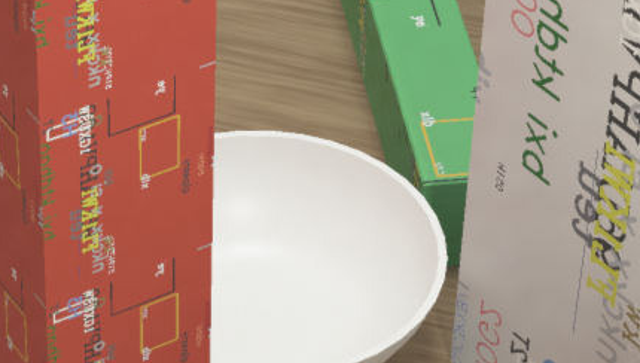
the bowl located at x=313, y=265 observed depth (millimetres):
1006
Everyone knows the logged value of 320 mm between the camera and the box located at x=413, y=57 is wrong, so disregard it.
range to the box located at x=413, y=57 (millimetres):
1045
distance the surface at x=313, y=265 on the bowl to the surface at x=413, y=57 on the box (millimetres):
97
